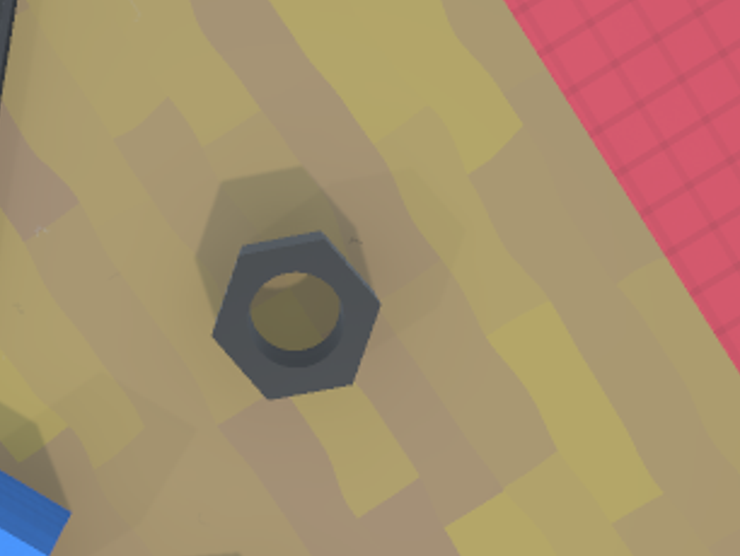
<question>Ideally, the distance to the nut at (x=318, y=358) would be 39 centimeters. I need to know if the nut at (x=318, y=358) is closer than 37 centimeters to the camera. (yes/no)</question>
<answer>Yes</answer>
